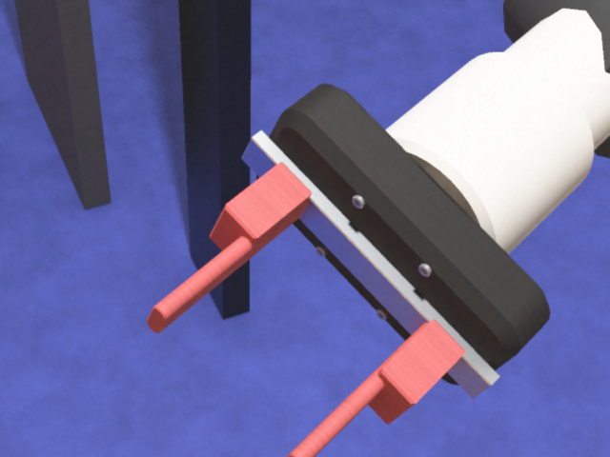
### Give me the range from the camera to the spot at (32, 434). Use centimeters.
Approximately 143.2 cm.

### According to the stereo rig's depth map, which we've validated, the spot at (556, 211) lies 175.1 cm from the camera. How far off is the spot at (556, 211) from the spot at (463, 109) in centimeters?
Approximately 135.4 cm.

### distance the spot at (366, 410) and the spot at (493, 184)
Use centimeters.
Approximately 108.4 cm.

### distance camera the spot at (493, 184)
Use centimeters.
Approximately 42.1 cm.

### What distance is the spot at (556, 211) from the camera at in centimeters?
175.1 cm.

